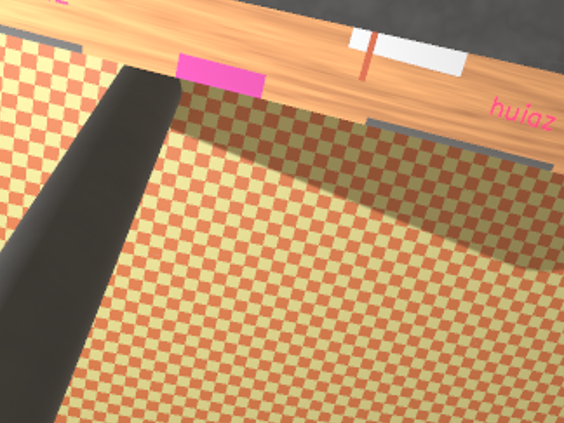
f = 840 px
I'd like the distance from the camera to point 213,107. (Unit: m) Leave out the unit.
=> 1.231
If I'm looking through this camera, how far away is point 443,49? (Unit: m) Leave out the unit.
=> 0.42
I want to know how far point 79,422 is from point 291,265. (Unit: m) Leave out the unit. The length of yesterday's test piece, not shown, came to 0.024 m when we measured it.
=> 0.48
